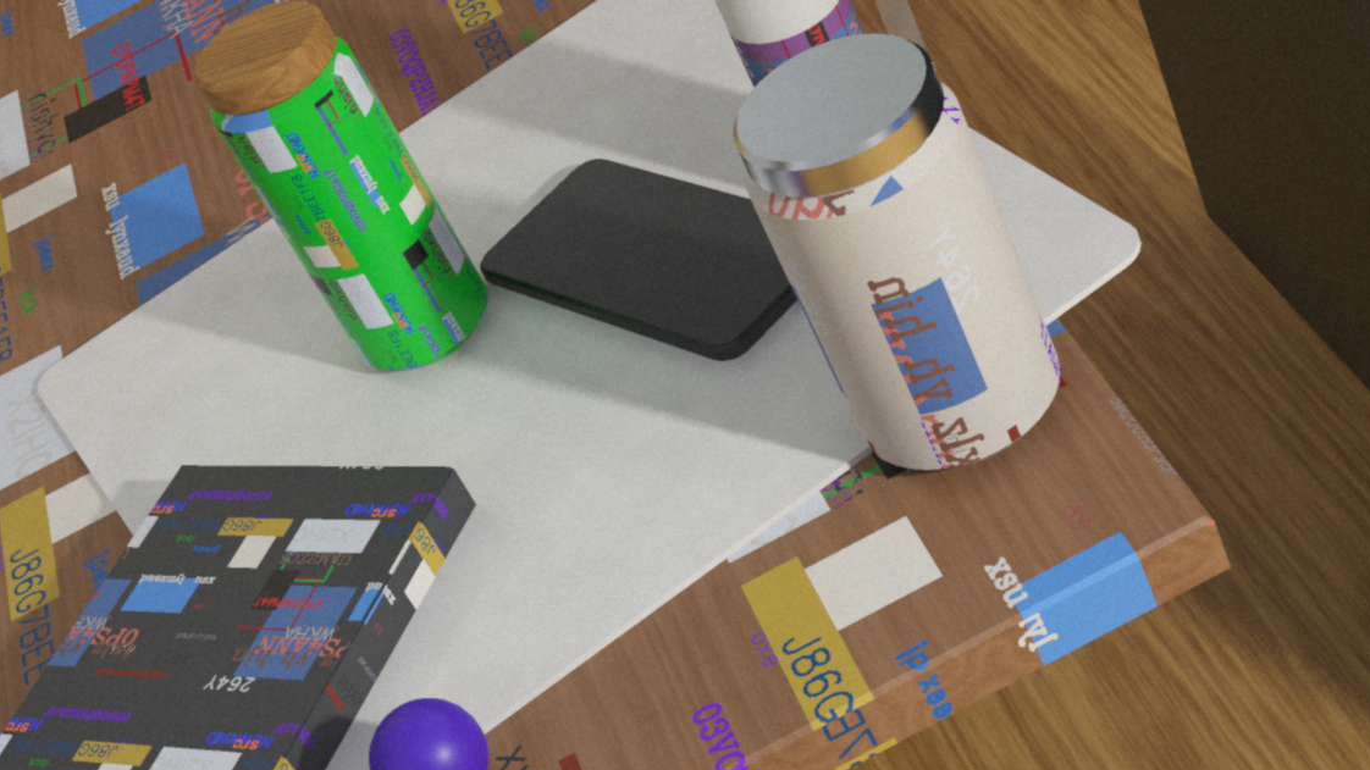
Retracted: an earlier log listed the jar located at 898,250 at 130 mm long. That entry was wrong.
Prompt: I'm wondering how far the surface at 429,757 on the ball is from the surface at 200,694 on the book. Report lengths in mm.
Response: 128

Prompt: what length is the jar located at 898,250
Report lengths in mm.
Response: 152

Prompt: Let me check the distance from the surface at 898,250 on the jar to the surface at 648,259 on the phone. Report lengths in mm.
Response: 233

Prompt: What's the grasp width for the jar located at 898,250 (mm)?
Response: 72

